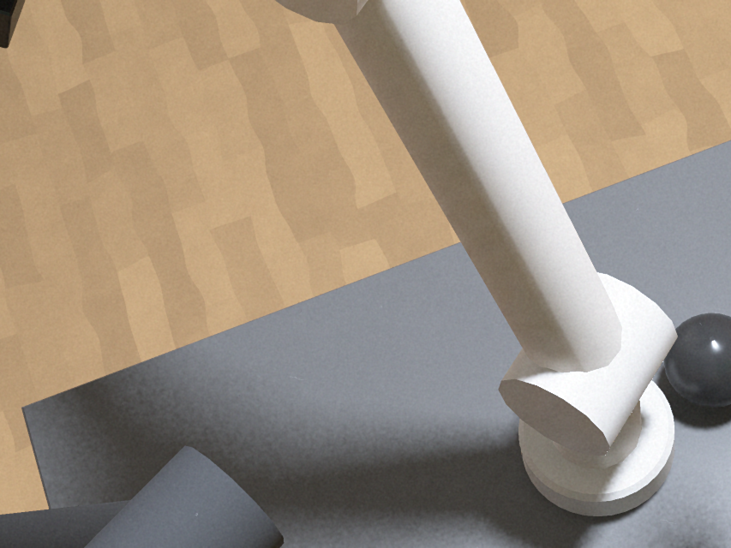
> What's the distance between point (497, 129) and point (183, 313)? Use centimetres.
about 149.9 centimeters
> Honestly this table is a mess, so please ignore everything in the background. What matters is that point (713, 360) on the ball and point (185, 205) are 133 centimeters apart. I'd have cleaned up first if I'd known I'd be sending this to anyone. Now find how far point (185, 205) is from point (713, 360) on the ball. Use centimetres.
133 centimeters
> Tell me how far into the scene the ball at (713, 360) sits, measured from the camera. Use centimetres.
about 128.3 centimeters
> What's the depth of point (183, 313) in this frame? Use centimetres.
about 244 centimeters
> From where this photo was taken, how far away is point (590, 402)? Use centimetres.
about 116.8 centimeters
